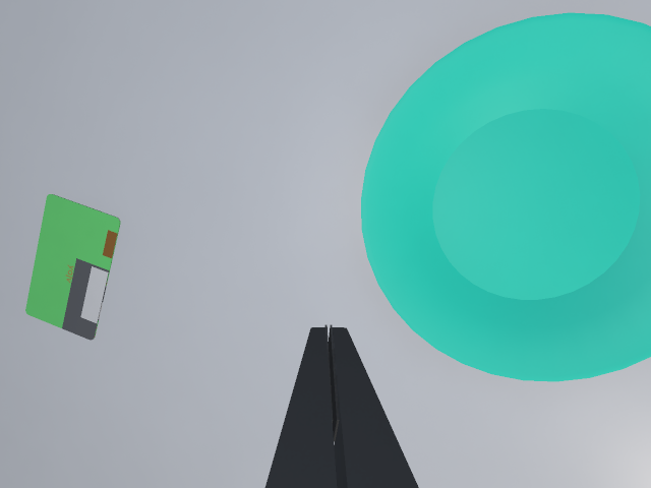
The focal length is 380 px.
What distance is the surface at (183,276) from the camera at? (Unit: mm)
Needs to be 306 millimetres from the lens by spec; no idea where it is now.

Roughly 233 millimetres from the viewpoint.

